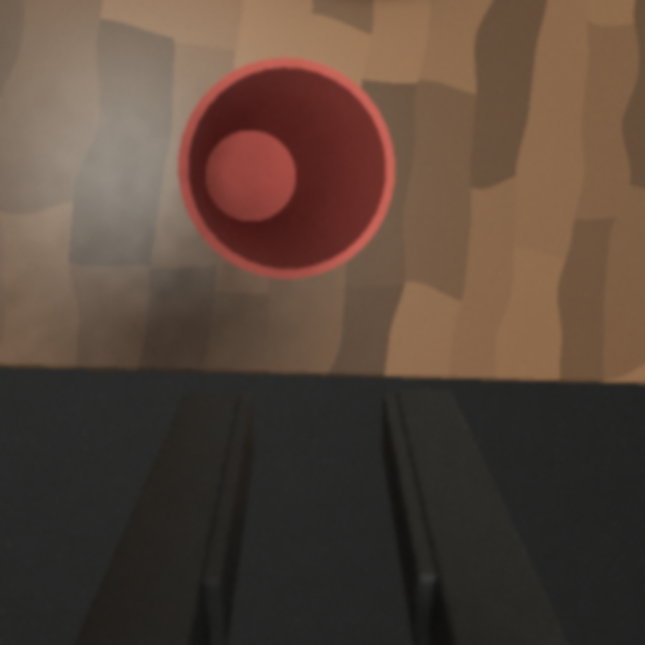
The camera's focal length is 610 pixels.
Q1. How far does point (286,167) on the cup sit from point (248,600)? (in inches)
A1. Around 43.4 inches, point to point.

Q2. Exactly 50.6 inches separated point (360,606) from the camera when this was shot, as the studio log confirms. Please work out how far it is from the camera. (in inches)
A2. 50.6 inches.

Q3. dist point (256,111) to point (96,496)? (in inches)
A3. 39.9 inches

